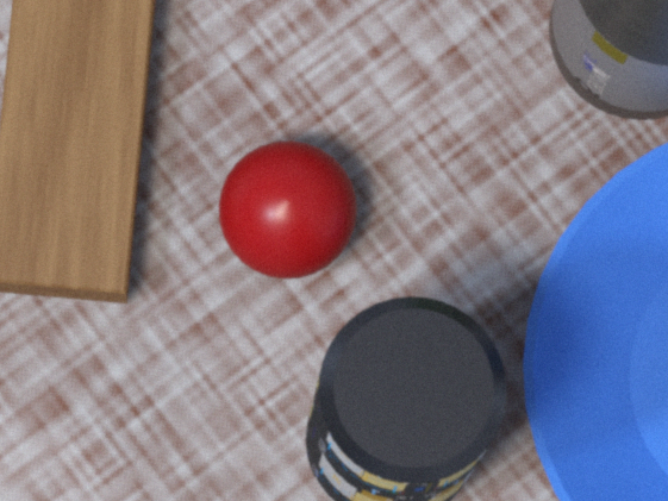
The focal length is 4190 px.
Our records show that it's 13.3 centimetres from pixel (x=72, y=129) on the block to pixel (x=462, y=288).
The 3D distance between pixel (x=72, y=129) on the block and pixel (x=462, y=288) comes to 13.3 centimetres.
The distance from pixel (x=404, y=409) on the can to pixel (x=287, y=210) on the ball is 12.1 centimetres.
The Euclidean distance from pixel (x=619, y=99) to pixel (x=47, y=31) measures 17.9 centimetres.
